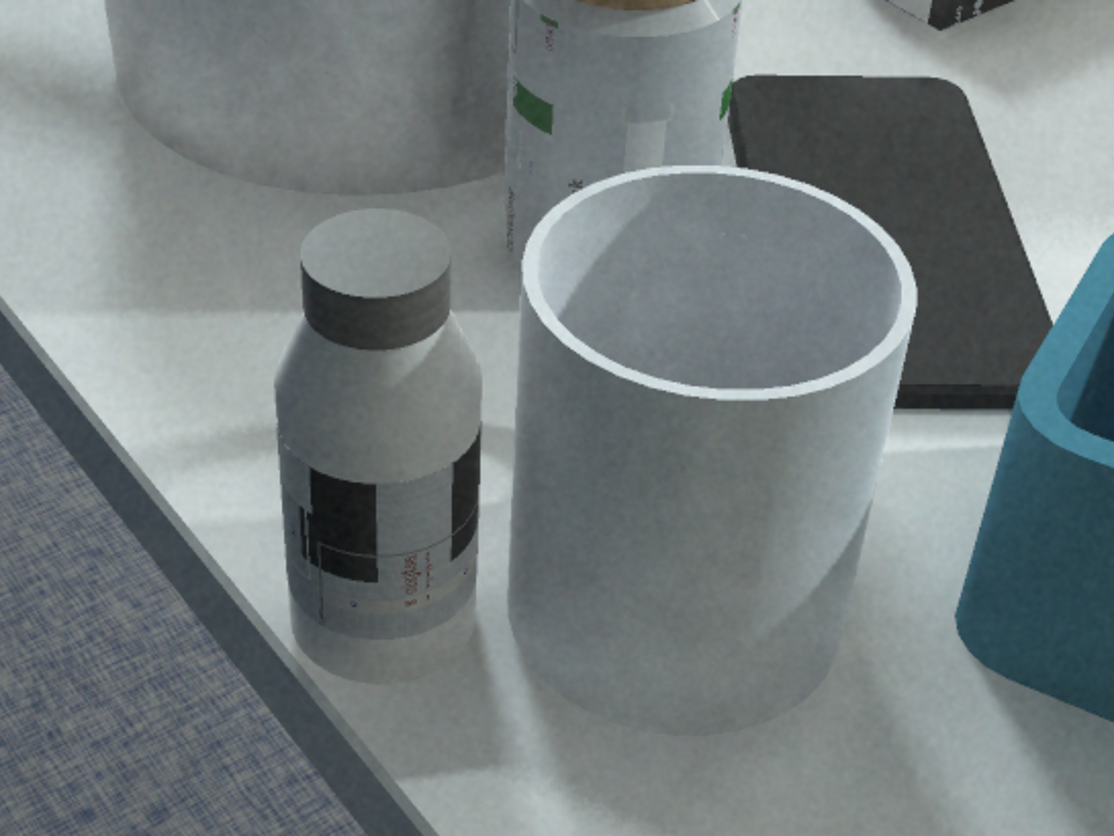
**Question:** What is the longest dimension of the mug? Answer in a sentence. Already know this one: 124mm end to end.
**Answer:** The stated value is 124mm.

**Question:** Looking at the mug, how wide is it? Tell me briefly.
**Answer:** 76mm

